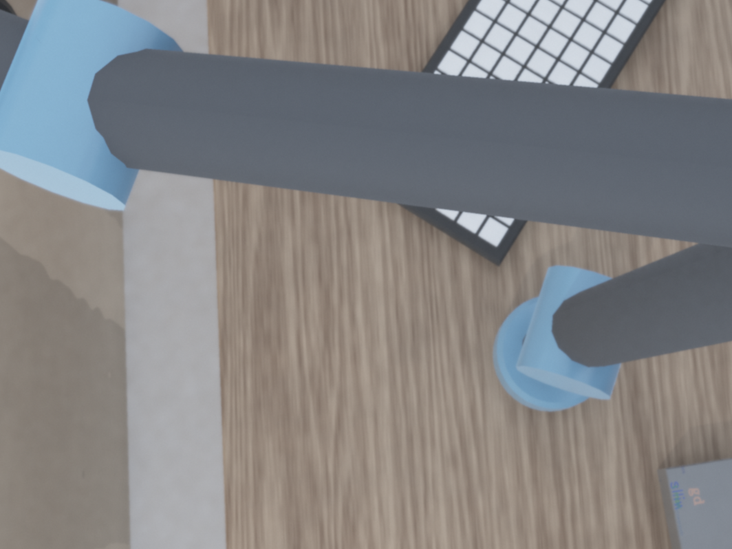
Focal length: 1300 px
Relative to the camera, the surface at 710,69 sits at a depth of 101.5 cm.
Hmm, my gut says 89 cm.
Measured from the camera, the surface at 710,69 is 101.5 cm away.
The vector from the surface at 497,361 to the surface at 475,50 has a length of 24.3 cm.
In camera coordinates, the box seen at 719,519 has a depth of 92.8 cm.
